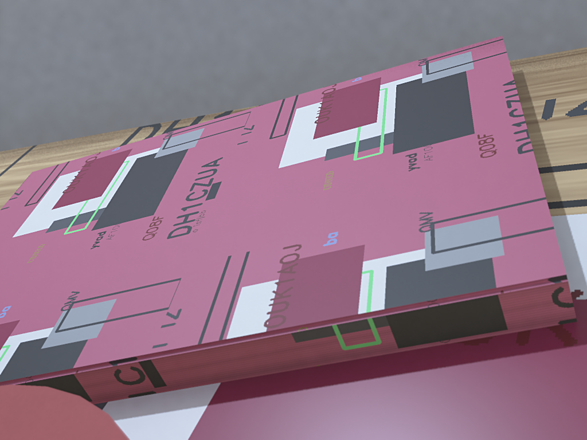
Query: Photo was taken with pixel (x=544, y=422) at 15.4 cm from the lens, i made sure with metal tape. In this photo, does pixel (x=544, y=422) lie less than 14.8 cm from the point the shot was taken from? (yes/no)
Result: No.
